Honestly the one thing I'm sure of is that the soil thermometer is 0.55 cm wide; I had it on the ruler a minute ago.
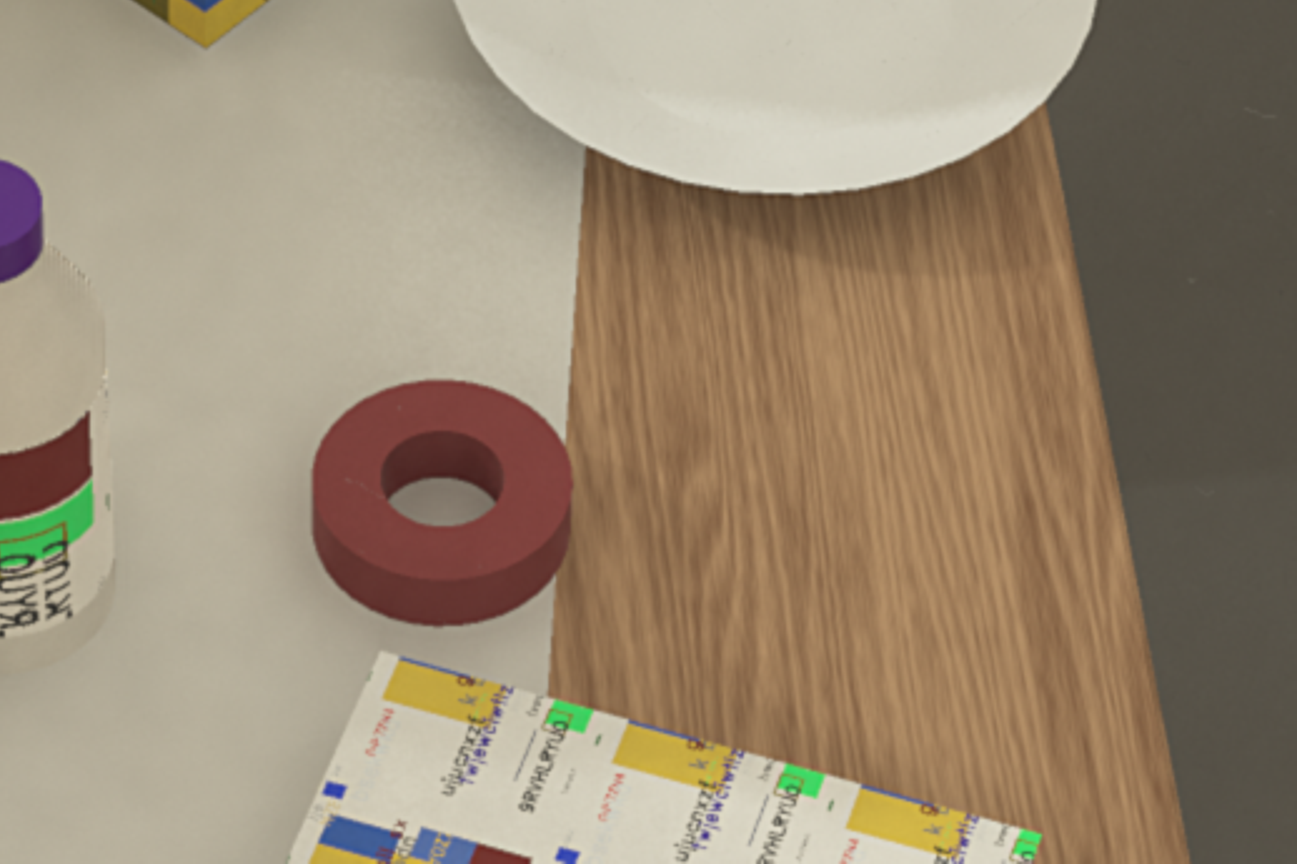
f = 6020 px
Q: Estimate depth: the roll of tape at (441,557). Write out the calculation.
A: Real size ~ 6.6 cm
Opposite edges: (314, 502), (572, 502)
Size in the image = 572 - 314 = 258 px
Depth = focal length * real size / size in the image = 6020 * 6.6 / 258 = 154.0 cm
